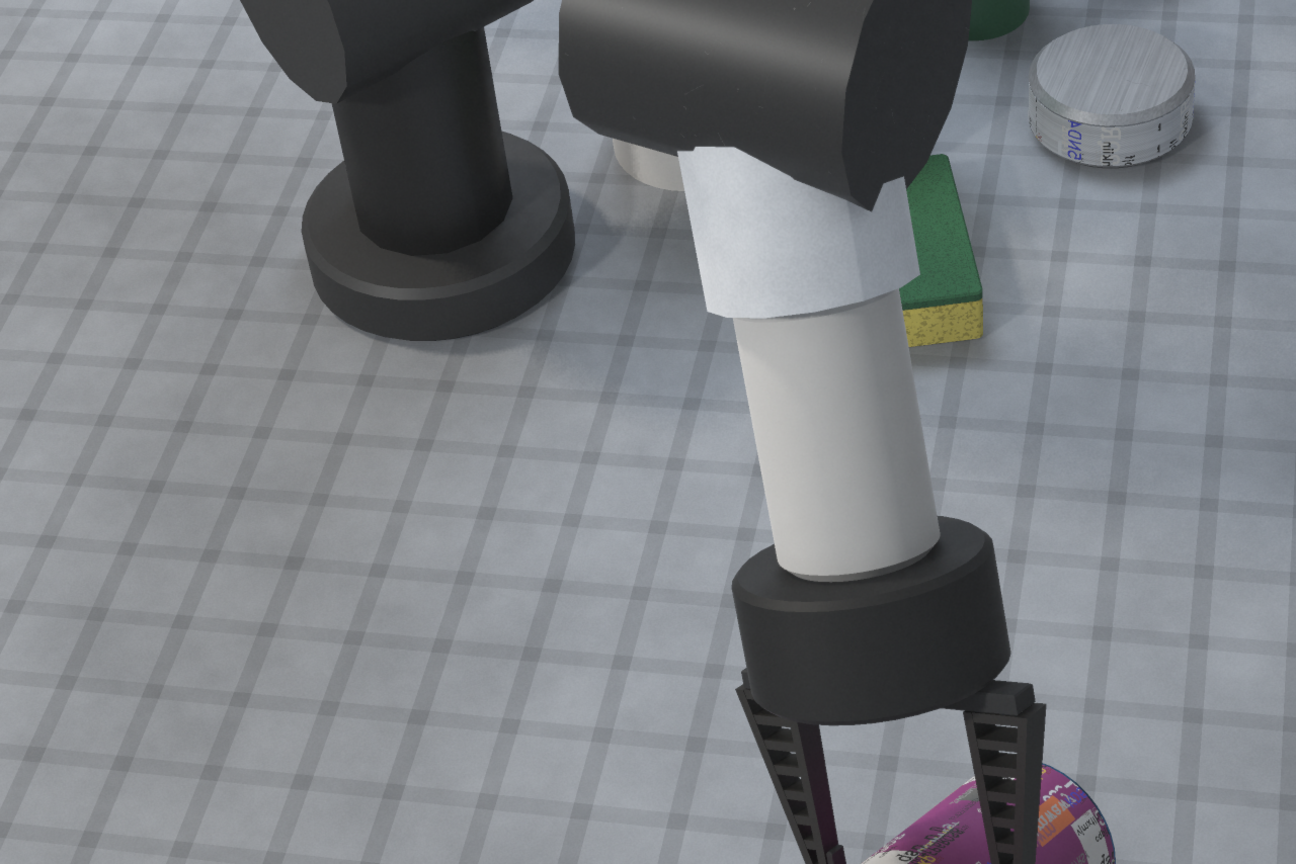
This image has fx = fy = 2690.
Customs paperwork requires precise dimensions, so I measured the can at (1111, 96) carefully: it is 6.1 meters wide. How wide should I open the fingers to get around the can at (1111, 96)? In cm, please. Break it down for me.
6.1 meters can't be right, so I'll go by the picture.
Distance ≈ 137.9 cm
Opposite edges: (1029, 96), (1194, 96)
Span in pixels = 1194 − 1029 = 165 px
Physical span = distance × span in pixels / focal length = 137.9 × 165 / 2690 = 8.5 cm
